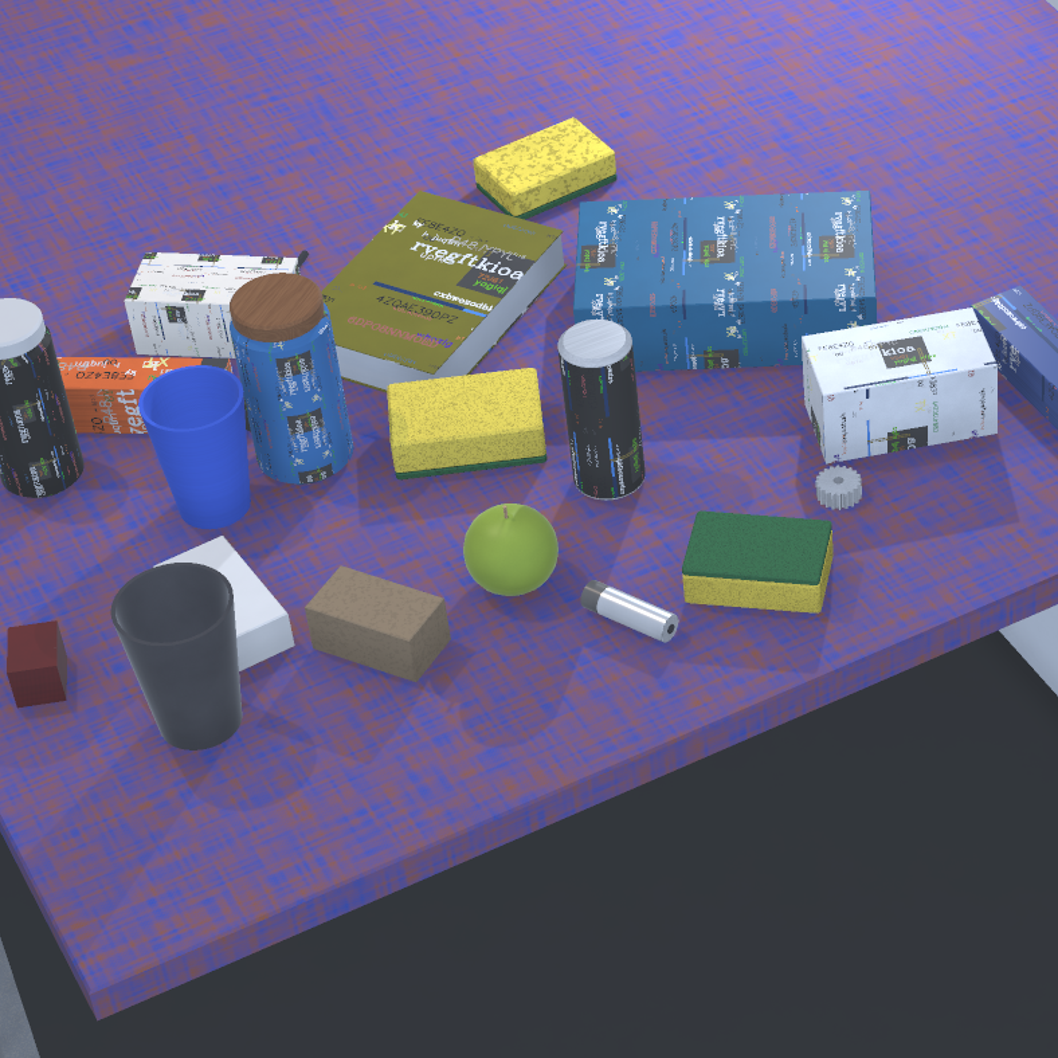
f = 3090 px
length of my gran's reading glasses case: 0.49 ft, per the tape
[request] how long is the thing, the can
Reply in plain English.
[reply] Roughly 0.5 ft.
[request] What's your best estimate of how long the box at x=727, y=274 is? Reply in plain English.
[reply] About 0.8 ft, I think.
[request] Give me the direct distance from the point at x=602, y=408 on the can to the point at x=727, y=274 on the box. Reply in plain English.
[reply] Estimated: 0.7 ft.
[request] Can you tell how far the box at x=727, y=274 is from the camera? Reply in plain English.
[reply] It's 7.8 ft away.
